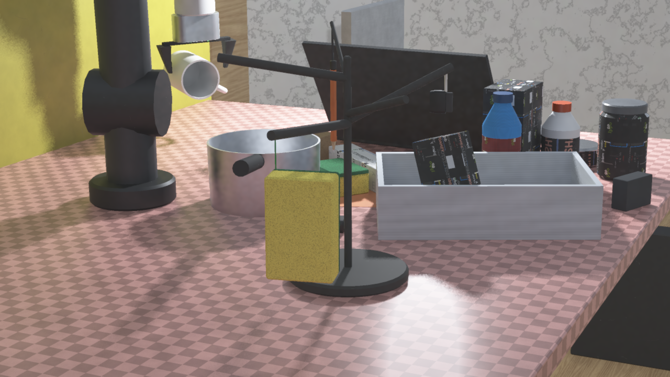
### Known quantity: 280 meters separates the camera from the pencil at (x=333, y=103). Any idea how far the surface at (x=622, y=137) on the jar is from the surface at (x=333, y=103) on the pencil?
0.55 meters.

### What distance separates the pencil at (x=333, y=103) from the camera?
Roughly 1.54 meters. The 280 meters figure must have the wrong number or unit.

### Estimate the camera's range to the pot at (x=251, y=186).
1.68 meters.

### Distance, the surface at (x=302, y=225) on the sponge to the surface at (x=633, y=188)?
0.67 meters.

